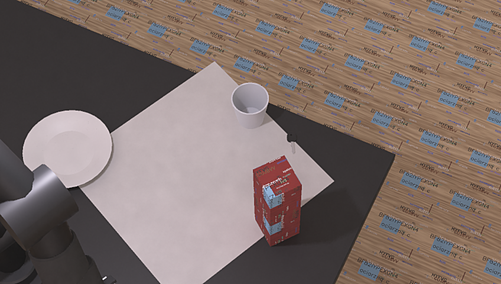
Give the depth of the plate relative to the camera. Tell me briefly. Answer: Maybe 2.1 m.
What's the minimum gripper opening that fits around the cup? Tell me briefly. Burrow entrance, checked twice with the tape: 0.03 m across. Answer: Around 0.07 m, I'd say.
